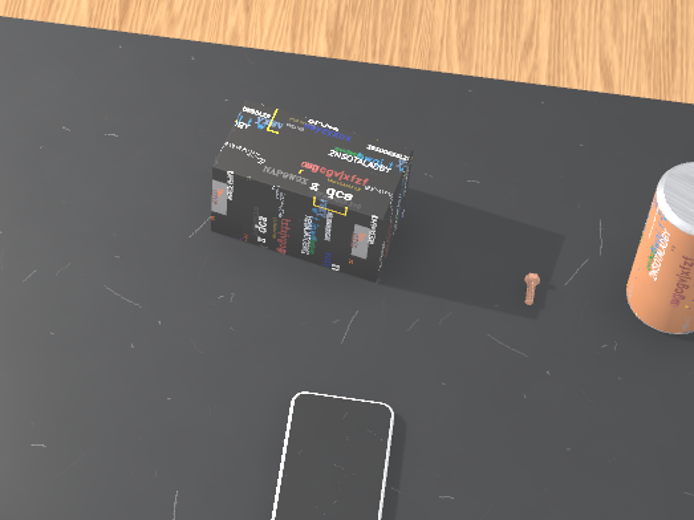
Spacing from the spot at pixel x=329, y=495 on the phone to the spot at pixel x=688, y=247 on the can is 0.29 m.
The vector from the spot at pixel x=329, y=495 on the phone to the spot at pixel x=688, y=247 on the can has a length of 0.29 m.
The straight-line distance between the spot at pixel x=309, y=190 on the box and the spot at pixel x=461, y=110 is 0.2 m.
